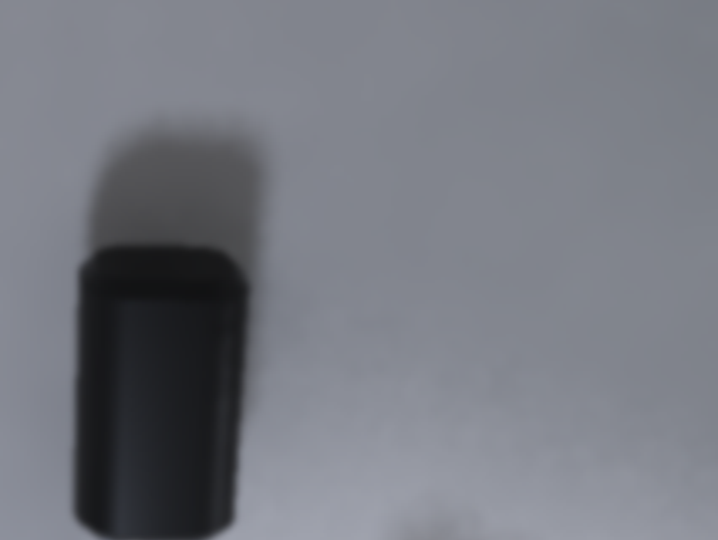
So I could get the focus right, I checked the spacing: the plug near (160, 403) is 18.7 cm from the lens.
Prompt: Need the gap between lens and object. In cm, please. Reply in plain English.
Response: 18.7 cm.

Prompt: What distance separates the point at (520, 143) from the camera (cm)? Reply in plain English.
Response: That's 20.6 cm.

